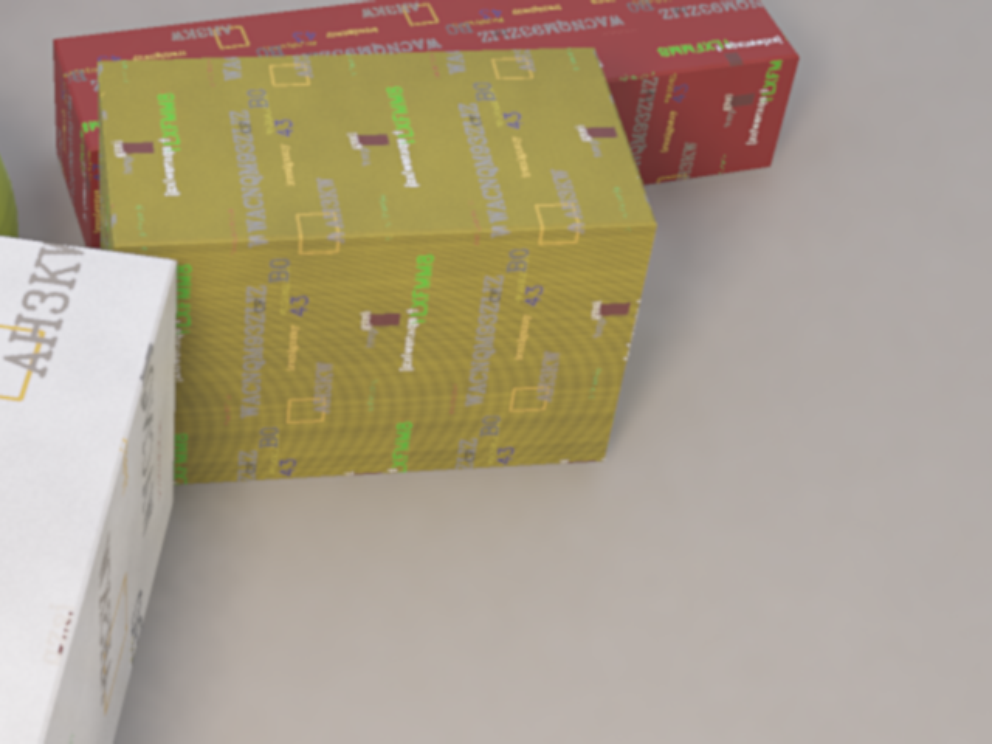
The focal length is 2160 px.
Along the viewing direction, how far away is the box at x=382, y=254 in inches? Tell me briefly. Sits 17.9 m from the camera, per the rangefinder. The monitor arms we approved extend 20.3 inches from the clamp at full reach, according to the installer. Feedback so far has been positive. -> About 17.9 inches, going by the photo. Is 17.9 m a typo?
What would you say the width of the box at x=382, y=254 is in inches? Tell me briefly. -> Close to 4 inches.
